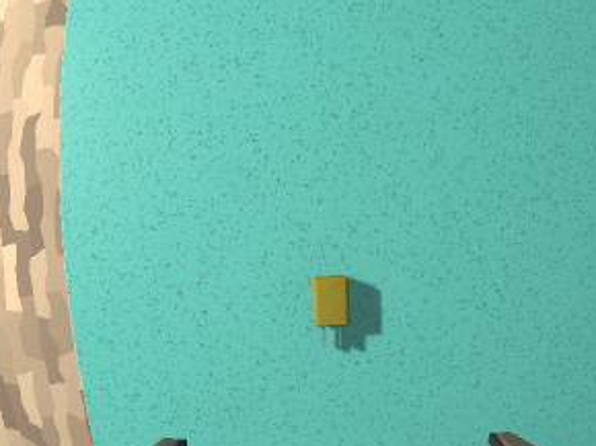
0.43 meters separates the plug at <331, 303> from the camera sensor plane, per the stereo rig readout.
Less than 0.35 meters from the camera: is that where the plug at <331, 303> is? No
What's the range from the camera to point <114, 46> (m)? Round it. 0.46 meters
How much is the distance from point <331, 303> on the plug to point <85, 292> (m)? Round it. 0.28 meters
